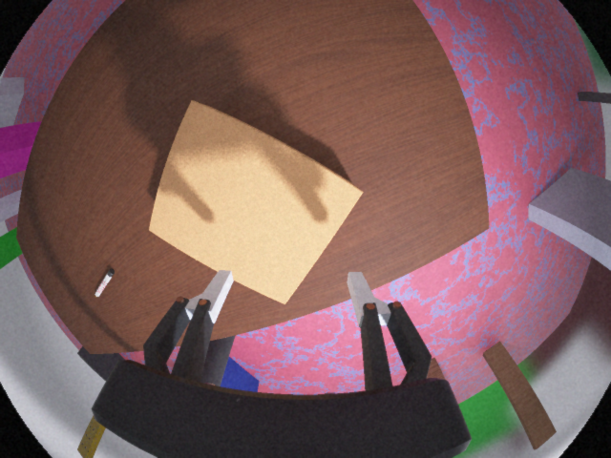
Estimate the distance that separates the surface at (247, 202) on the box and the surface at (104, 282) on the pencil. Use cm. My estimate is 31.5 cm.
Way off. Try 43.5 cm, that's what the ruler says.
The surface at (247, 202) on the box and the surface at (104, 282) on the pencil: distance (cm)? I'll go with the given 43.5 cm.
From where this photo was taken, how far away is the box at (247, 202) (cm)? Depth: 21.4 cm.
